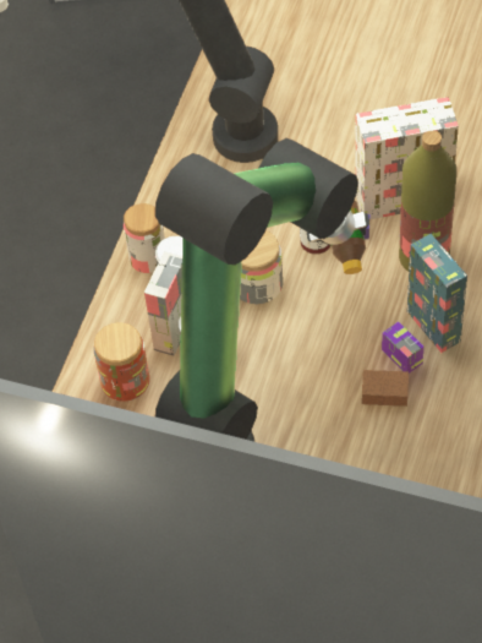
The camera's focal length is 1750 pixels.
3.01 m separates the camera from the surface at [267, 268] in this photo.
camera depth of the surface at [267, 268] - 3.01 m.
